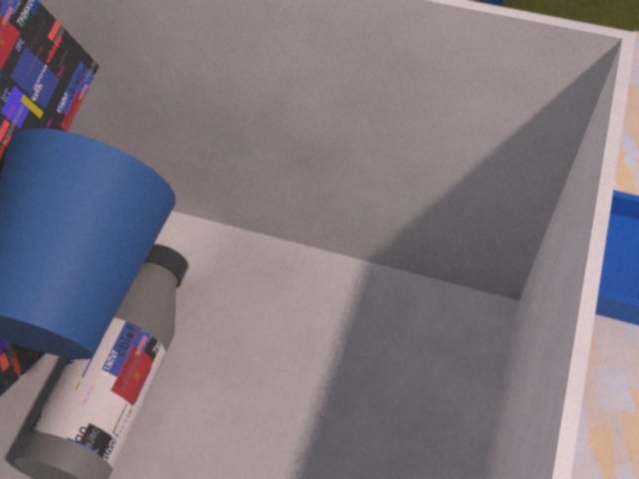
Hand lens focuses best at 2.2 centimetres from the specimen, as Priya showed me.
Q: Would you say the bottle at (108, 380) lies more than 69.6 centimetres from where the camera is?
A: no
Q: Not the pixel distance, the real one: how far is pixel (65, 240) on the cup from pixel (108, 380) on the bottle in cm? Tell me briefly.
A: It comes to 14.5 centimetres.
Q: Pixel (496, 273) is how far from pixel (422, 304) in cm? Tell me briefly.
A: 5 centimetres
